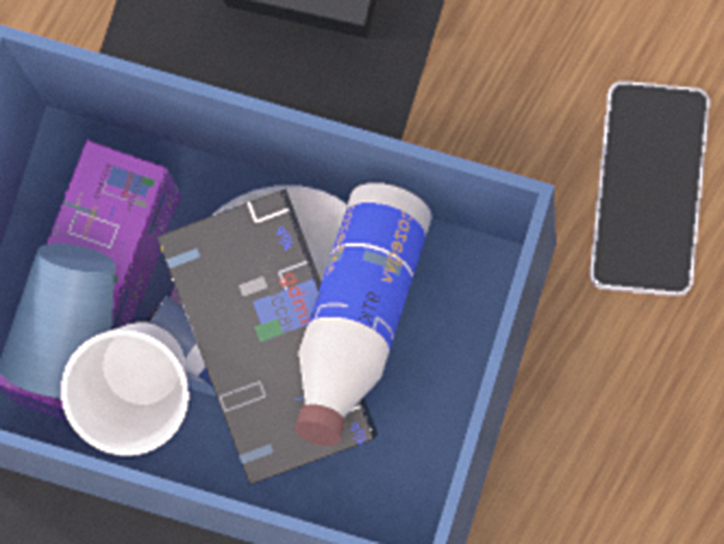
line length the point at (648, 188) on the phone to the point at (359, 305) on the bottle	0.3 m.
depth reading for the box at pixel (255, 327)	2.56 m.
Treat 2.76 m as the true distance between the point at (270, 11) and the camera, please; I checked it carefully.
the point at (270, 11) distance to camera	2.76 m.
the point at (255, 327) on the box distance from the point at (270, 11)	0.29 m.
